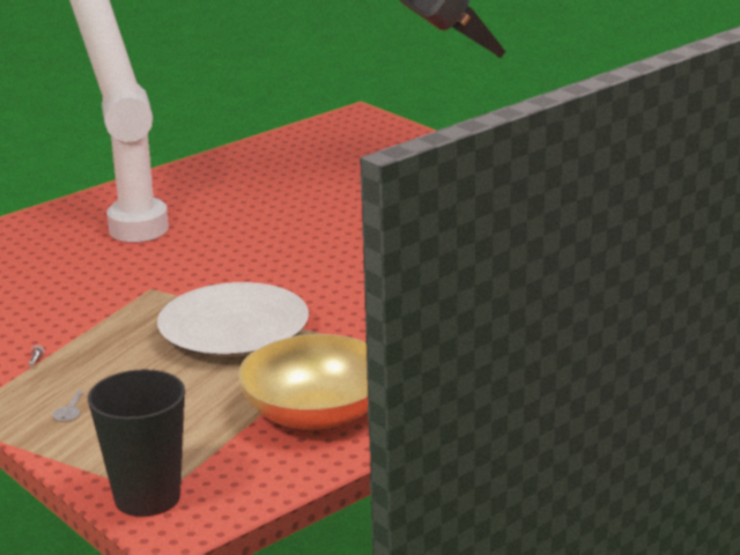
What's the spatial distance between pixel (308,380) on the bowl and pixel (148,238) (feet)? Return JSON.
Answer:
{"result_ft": 1.4}
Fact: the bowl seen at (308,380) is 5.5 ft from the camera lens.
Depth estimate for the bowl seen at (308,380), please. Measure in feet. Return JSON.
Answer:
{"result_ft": 5.5}
